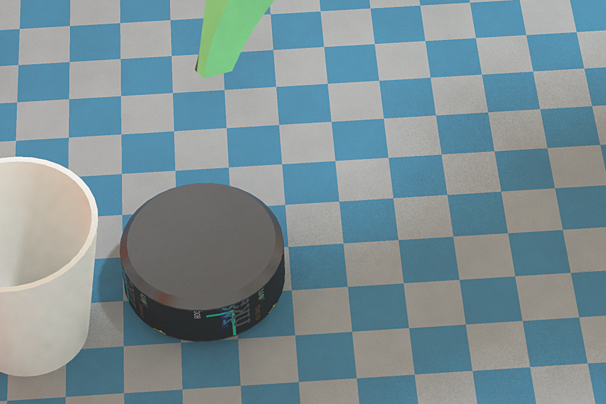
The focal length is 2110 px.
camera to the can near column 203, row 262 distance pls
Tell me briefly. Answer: 108.1 cm or so.
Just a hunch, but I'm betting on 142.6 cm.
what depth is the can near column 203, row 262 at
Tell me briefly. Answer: 108.1 cm or so.
